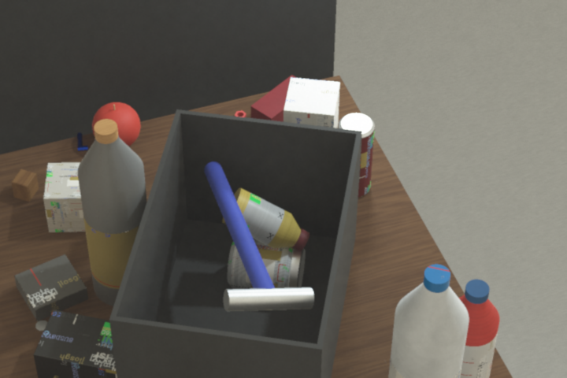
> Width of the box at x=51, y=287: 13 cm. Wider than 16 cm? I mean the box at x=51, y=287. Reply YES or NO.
NO
